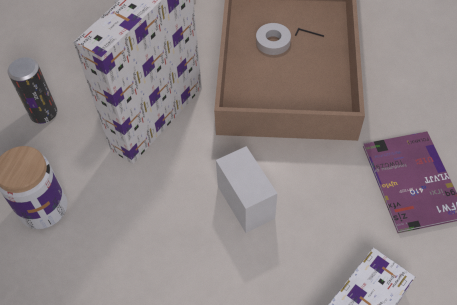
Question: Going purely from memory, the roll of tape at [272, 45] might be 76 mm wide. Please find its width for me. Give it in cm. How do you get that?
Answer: Depth: about 121.1 cm
Edges: (256, 38), (290, 38)
Apparent size = 290 - 256 = 34 px
Focal length: about 600 px
Actual size = depth * apparent size / focal length = 121.1 * 34 / 600 = 6.9 cm
